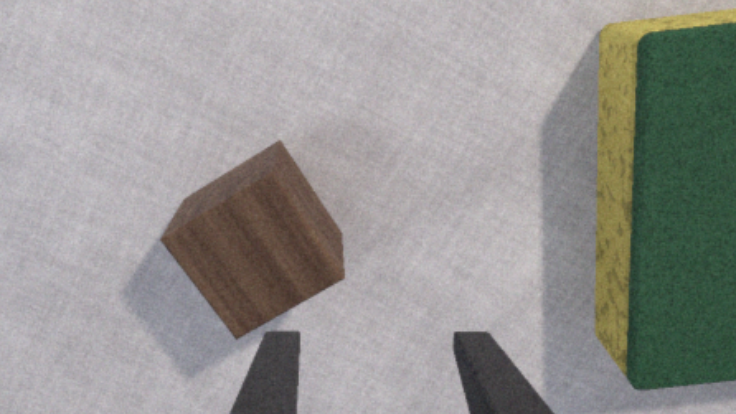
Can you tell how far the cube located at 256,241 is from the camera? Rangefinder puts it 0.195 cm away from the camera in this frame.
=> It looks closer to 0.195 meters, so I'd double-check that 0.195 cm.
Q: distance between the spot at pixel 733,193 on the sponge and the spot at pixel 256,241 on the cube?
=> 0.135 meters
